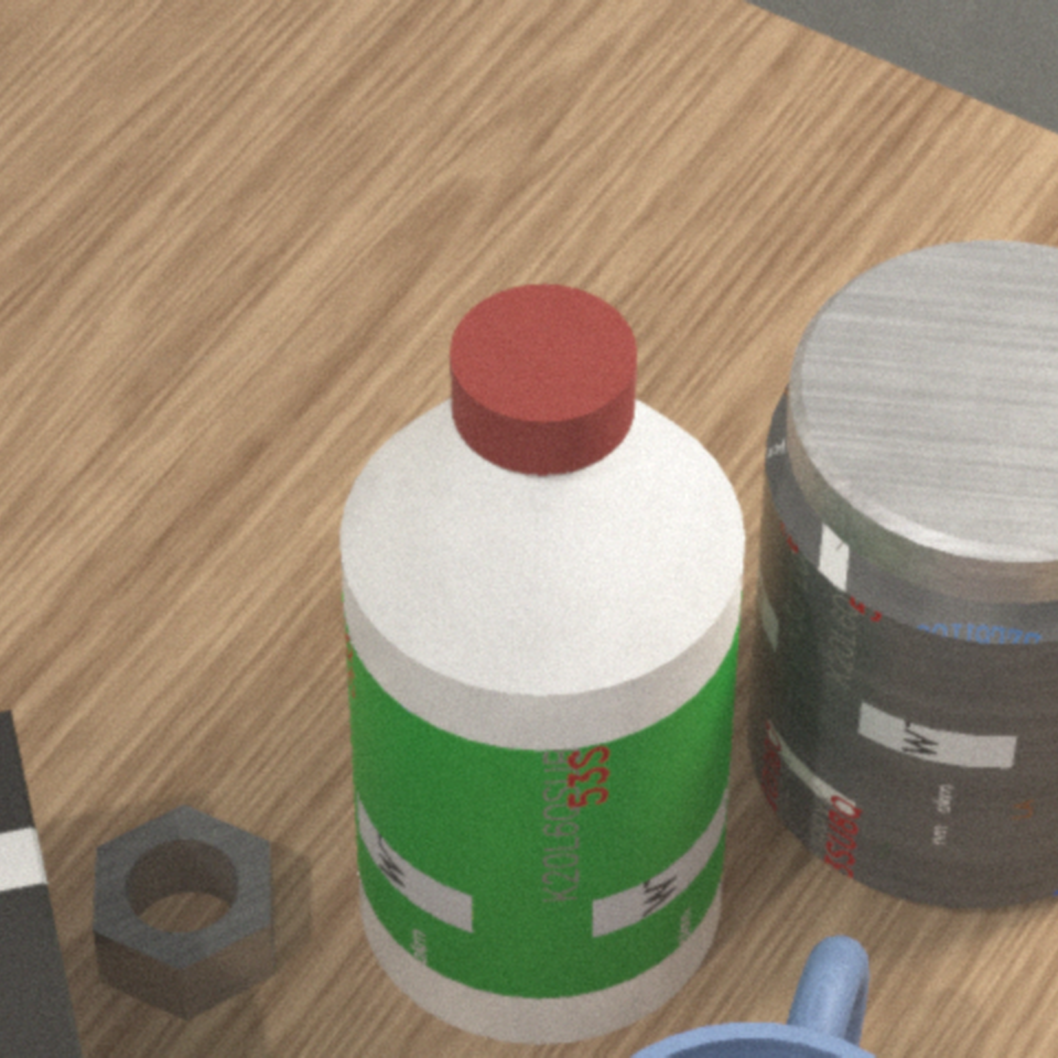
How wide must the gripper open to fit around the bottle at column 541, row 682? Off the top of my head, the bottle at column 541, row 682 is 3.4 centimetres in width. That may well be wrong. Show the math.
Distance ≈ 68.4 cm
Opposite edges: (348, 672), (738, 655)
Span in pixels = √((738 - 348)² + (672 - 655)²) = 390 px
Focal length ≈ 4020 px
True span = distance · span in pixels / focal length = 68.4 · 390 / 4020 = 6.6 cm
